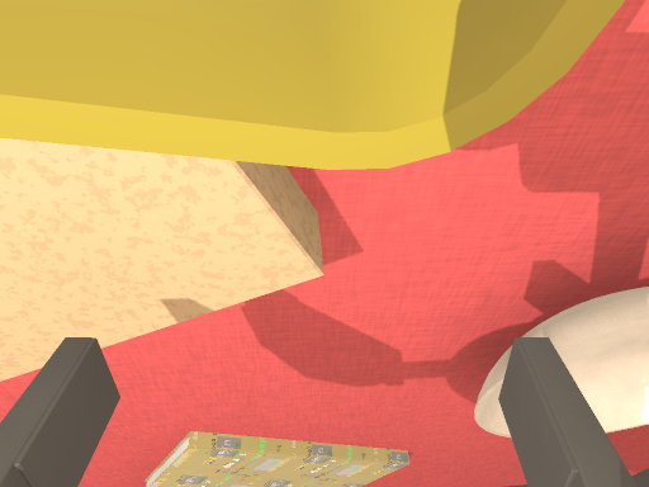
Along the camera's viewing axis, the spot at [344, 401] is 29.7 centimeters out.
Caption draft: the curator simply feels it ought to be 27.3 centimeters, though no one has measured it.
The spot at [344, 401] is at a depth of 29.7 centimeters.
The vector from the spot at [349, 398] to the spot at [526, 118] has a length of 21.1 centimeters.
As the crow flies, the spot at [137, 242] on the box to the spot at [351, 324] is 12.3 centimeters.
